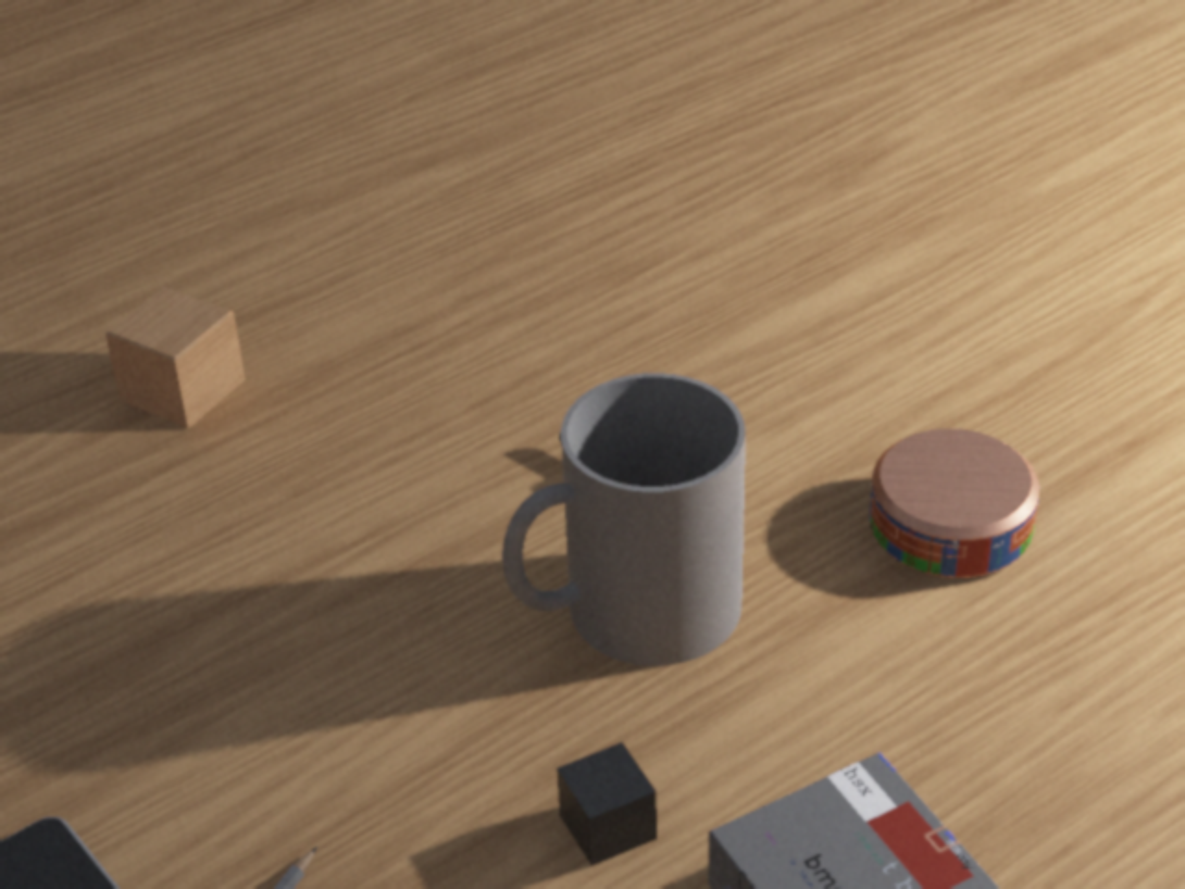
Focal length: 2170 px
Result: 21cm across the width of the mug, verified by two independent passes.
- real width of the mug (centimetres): 21
